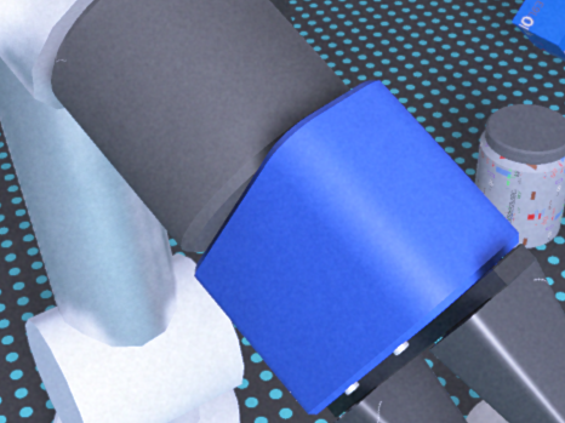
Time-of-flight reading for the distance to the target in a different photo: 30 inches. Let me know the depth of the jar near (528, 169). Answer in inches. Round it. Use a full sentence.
Seen from the camera, the jar near (528, 169) lies at a depth of 34 inches.
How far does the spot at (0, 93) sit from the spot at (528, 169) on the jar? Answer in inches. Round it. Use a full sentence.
As the crow flies, the spot at (528, 169) on the jar to the spot at (0, 93) is 19 inches.
